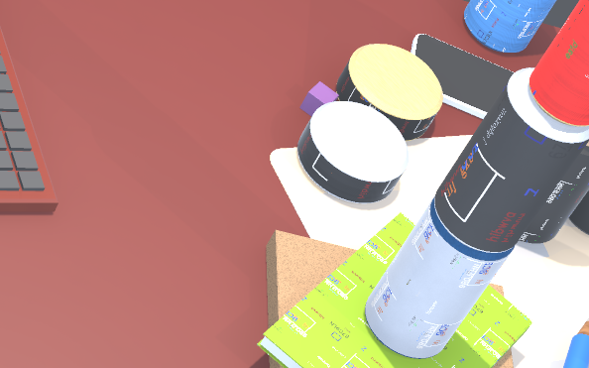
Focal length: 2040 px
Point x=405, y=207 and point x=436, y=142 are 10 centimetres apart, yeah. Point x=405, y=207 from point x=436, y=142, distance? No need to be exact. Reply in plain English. The vector from point x=405, y=207 to point x=436, y=142 has a length of 10 centimetres.
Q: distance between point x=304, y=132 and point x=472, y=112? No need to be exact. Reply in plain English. Going straight from point x=304, y=132 to point x=472, y=112 covers 21 centimetres.
